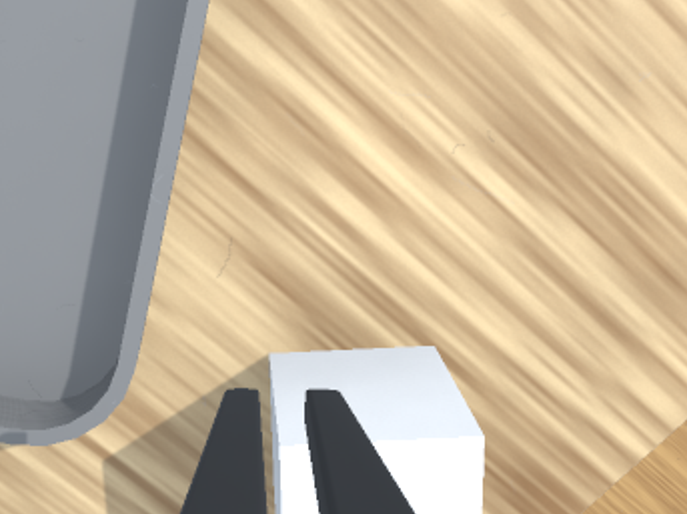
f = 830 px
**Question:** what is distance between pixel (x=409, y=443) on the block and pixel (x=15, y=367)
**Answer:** 11.3 centimetres

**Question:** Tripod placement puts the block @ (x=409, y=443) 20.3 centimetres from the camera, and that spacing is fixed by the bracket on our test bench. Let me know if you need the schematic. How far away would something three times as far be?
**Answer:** 60.9 centimetres

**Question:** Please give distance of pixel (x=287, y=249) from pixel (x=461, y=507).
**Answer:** 7.9 centimetres

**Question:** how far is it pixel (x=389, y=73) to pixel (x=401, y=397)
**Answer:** 8.5 centimetres

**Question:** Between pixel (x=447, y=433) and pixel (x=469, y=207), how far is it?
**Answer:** 6.5 centimetres

